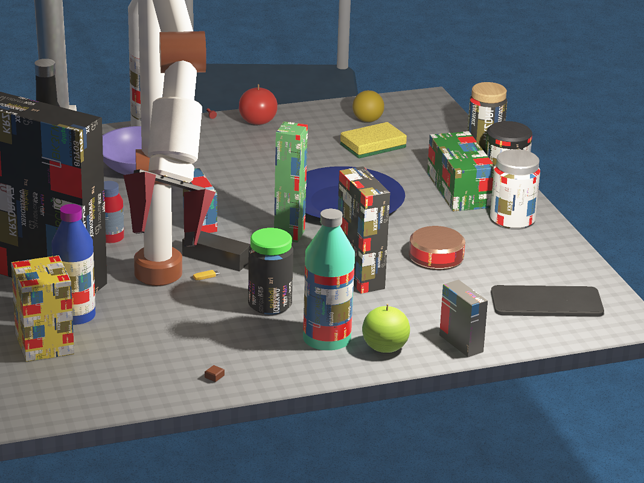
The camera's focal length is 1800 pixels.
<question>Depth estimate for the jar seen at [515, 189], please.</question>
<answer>approximately 2.83 metres</answer>
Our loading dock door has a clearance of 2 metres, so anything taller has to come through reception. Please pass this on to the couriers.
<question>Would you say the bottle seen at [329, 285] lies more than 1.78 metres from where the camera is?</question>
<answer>yes</answer>
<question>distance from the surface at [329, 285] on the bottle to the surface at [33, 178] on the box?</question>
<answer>approximately 0.46 metres</answer>
